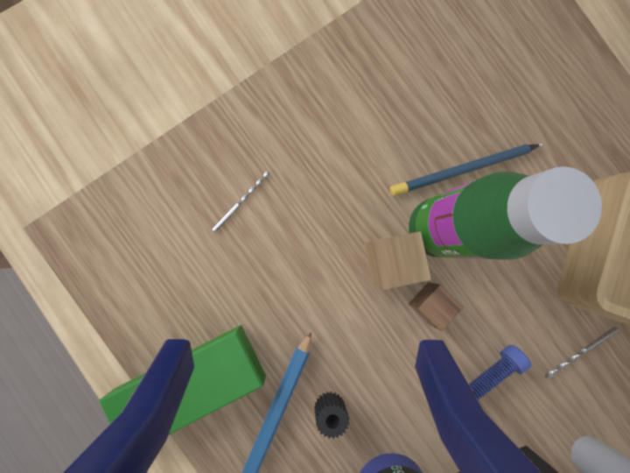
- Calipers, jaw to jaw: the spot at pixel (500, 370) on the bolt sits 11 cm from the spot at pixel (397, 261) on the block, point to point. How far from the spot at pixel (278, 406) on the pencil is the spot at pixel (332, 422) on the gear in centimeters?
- Roughly 3.8 cm.
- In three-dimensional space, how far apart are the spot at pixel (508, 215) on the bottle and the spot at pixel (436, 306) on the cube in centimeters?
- Roughly 10.1 cm.
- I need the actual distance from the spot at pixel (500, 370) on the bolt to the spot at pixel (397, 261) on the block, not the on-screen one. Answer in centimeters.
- 11 cm.
